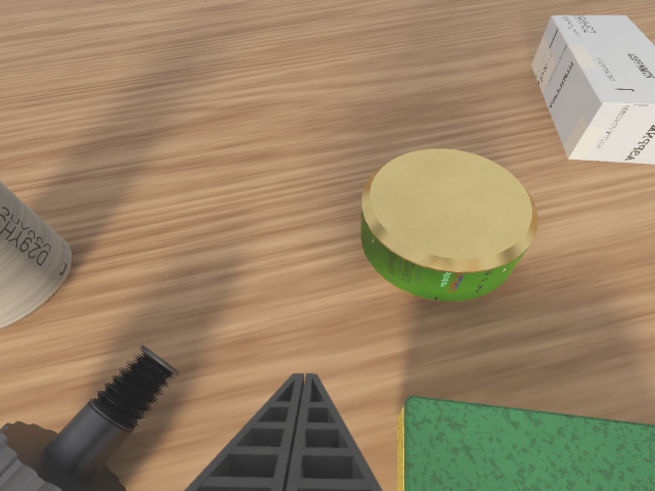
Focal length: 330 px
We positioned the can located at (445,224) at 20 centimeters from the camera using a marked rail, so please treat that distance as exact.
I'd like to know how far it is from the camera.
20 centimeters
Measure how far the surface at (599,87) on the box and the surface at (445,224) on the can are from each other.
~19.8 centimeters
